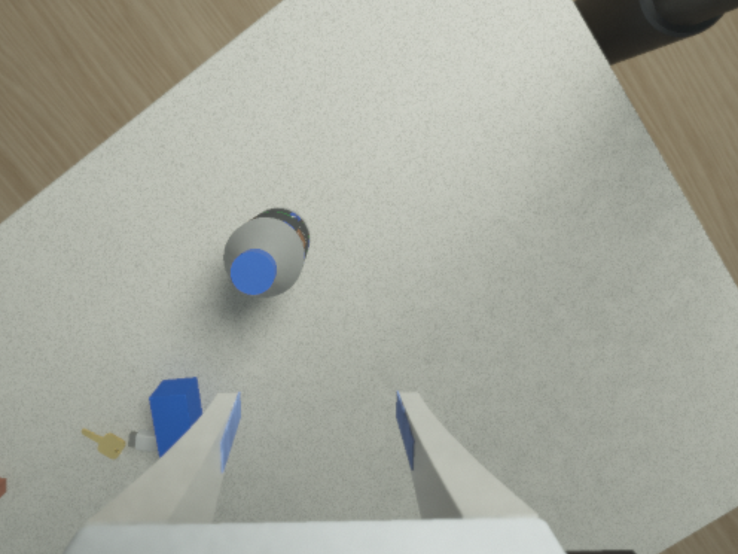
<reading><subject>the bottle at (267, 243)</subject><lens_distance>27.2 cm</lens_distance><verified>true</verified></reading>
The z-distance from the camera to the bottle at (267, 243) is 27.2 cm.
